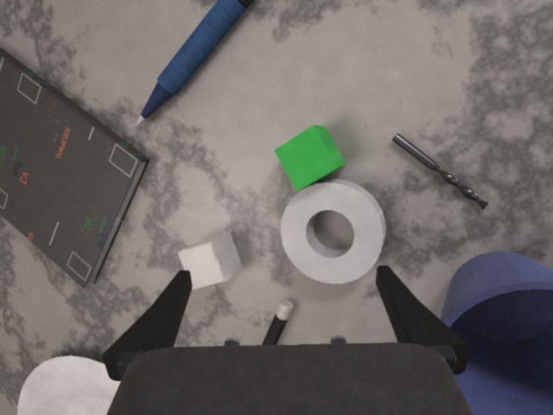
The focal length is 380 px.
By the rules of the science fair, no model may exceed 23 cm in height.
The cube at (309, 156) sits 23 cm from the camera.
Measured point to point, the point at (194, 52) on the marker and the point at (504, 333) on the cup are 27 cm apart.
